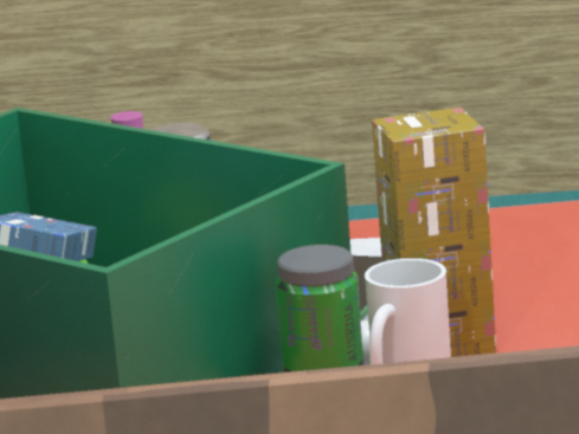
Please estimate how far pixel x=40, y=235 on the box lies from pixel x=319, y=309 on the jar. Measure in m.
About 0.28 m
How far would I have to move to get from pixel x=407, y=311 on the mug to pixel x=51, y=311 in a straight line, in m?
About 0.29 m
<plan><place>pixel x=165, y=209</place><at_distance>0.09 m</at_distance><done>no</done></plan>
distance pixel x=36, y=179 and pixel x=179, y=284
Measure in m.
About 0.43 m
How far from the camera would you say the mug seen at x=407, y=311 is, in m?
About 1.95 m
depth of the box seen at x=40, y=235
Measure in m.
About 2.07 m
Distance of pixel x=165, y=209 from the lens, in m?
About 2.21 m
